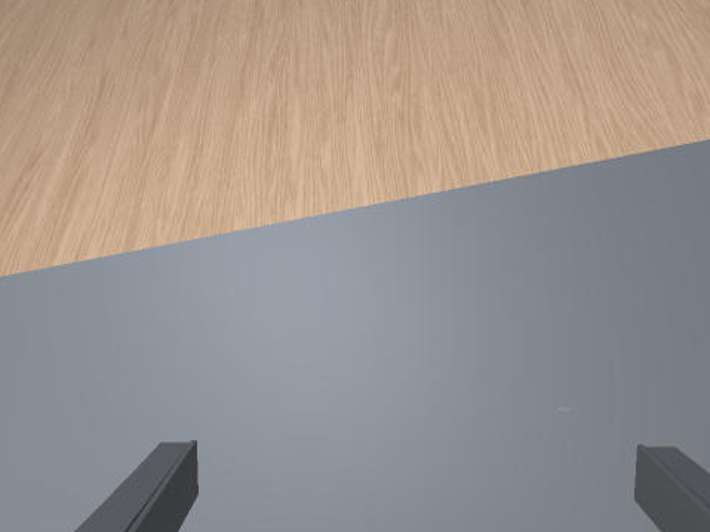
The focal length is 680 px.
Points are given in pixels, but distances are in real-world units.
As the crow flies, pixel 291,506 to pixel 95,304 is 161 mm.
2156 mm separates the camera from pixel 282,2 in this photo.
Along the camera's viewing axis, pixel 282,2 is 2156 mm out.
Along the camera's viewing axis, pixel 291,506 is 254 mm out.
